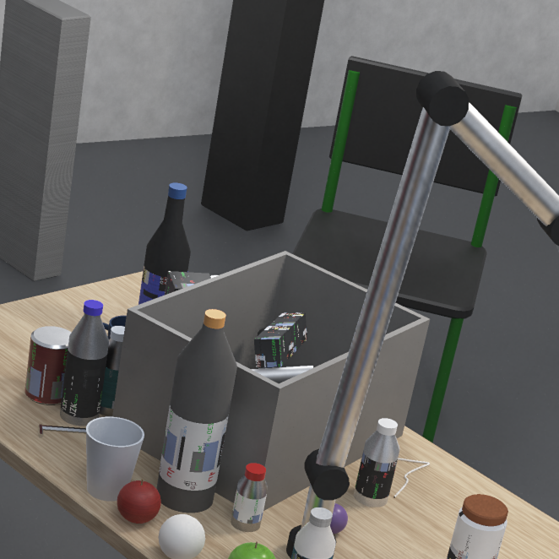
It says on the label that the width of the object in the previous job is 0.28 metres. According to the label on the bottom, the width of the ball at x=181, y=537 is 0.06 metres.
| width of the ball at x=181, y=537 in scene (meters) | 0.06 |
